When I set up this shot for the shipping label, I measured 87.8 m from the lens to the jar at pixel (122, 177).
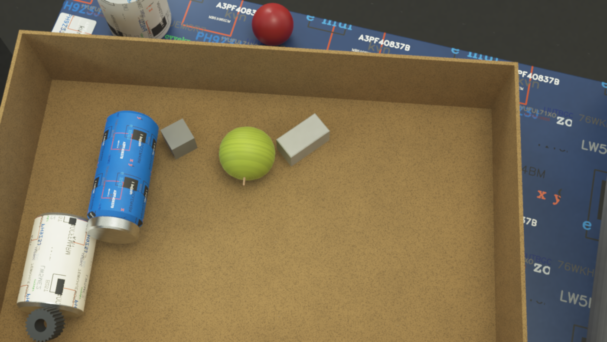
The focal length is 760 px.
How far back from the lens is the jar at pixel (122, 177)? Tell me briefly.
It looks closer to 87.8 cm, so I'd double-check that 87.8 m.

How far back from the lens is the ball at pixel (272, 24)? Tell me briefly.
I'd estimate 99.7 cm.

